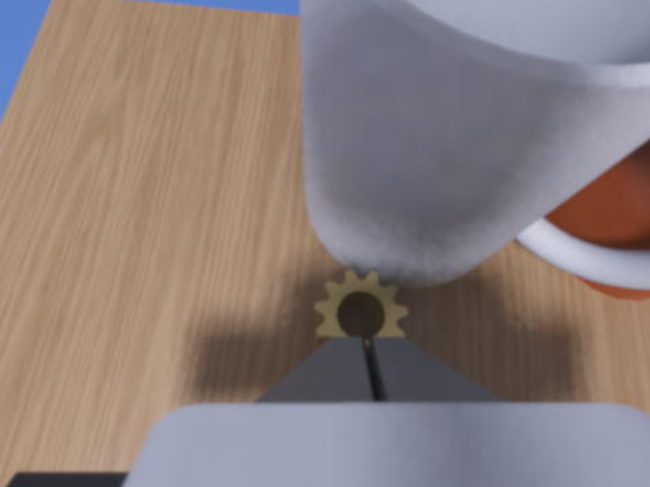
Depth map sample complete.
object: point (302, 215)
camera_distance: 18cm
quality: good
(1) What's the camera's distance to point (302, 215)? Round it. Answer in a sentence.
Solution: The camera sees point (302, 215) at a depth of 18cm.
